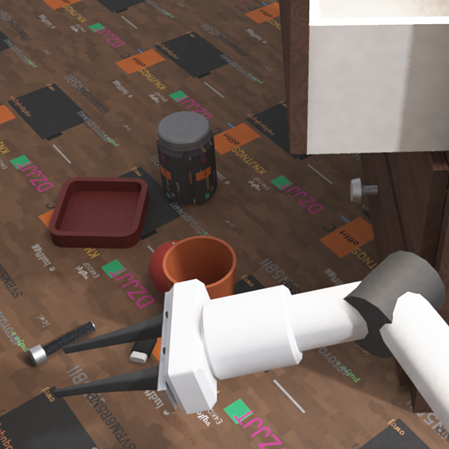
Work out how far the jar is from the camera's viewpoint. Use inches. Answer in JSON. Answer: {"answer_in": 36.7}
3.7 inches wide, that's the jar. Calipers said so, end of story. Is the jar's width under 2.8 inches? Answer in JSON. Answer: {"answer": false}
